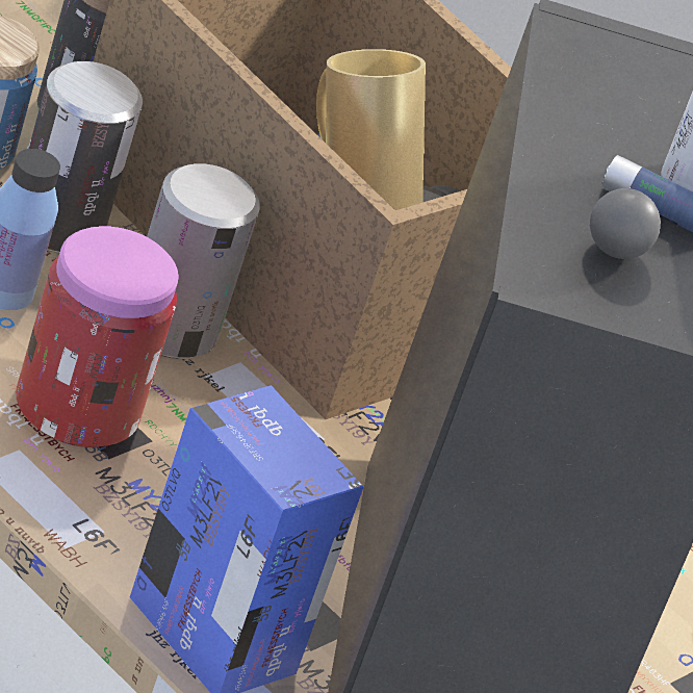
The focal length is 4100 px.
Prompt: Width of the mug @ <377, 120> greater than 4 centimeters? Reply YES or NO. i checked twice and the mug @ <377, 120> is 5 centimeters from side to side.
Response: YES

